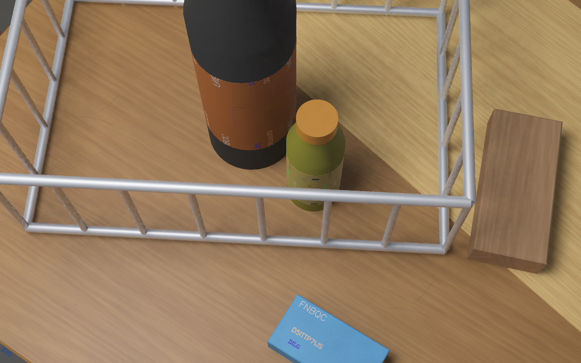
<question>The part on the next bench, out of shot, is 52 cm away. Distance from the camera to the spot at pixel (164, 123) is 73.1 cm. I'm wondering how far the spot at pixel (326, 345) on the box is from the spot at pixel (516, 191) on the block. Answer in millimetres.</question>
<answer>Around 198 millimeters.</answer>
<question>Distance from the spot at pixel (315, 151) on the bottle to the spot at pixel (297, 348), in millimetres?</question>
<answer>Around 153 millimeters.</answer>
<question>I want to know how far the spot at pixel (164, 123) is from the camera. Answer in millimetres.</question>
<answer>731 millimeters.</answer>
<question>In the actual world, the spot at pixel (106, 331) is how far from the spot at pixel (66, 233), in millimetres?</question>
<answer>Around 89 millimeters.</answer>
